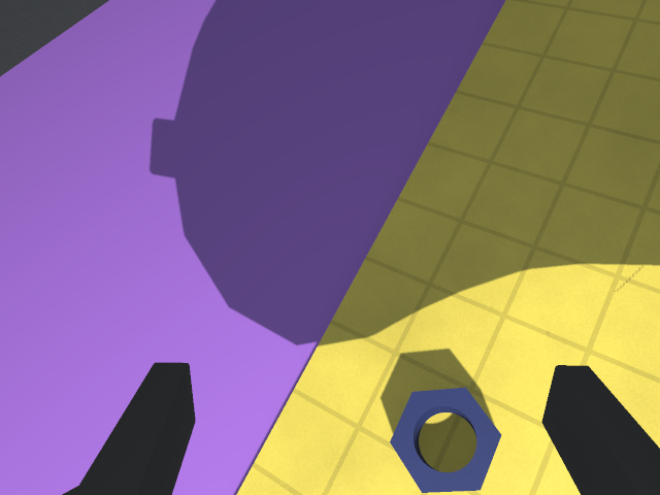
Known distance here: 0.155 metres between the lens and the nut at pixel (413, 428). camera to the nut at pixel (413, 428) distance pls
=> 0.155 metres
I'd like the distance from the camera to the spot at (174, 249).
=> about 0.228 metres
